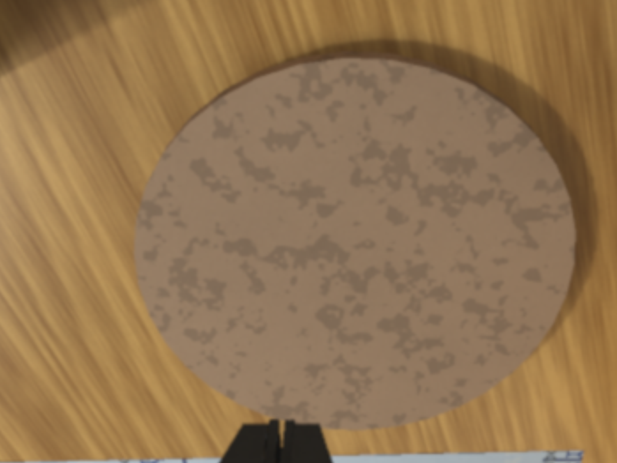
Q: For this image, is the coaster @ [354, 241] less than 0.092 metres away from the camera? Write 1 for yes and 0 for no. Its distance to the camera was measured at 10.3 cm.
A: 0
